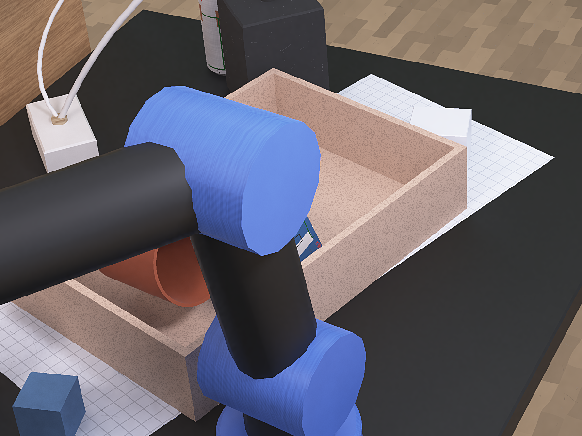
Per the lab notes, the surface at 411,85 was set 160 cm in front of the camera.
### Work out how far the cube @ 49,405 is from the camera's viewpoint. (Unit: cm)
113.8 cm from the camera.

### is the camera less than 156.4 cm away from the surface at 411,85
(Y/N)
N

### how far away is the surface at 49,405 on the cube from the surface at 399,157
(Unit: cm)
Straight line: 48.1 cm.

